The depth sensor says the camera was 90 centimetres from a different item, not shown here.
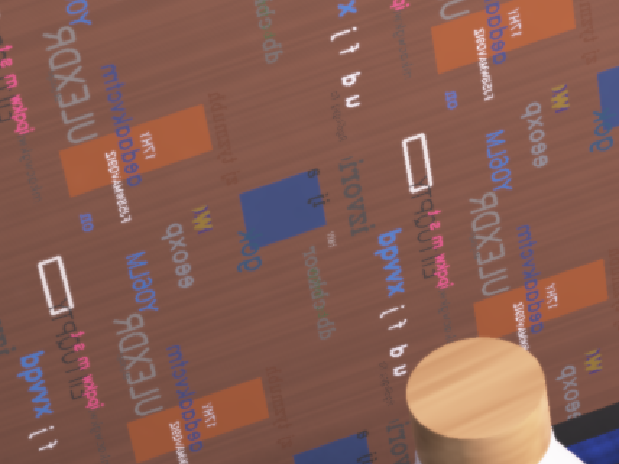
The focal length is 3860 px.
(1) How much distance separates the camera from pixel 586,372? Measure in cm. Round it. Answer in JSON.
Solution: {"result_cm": 105}
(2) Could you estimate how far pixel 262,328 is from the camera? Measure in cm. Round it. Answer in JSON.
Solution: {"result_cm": 100}
